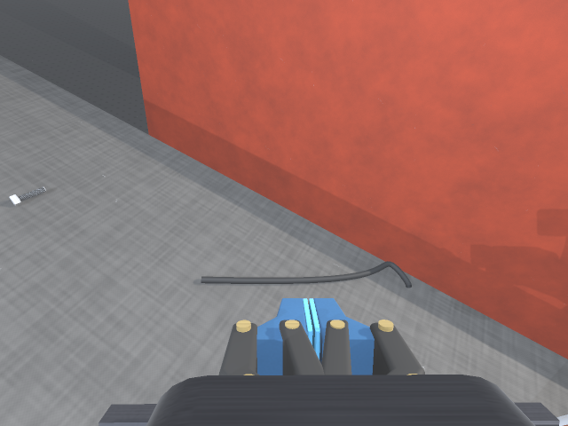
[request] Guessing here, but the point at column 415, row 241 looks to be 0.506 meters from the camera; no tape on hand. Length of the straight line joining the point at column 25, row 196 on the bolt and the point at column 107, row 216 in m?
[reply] 0.081
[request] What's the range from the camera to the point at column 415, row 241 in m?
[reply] 0.659
